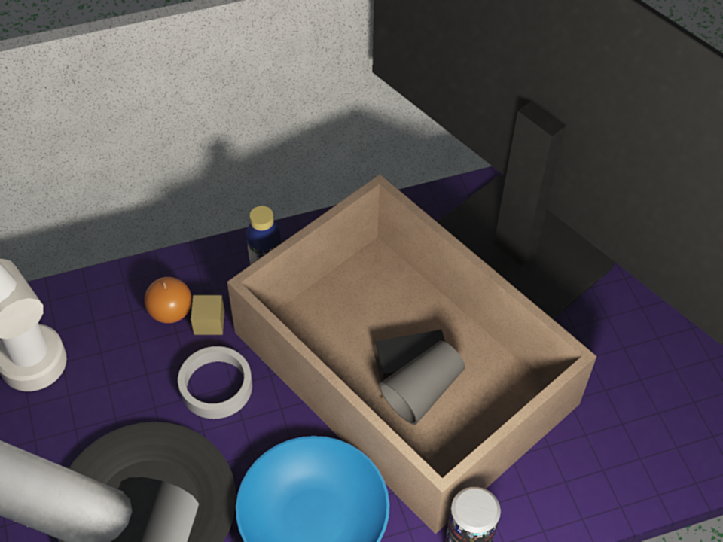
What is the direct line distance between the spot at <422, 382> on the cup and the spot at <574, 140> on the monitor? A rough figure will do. 34 cm
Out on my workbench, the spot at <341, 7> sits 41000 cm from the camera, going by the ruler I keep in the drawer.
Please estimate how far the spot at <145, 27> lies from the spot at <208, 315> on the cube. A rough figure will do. 39 cm
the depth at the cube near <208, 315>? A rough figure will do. 147 cm
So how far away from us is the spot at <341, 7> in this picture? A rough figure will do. It looks closer to 156 cm, so I'd double-check that 41000 cm.
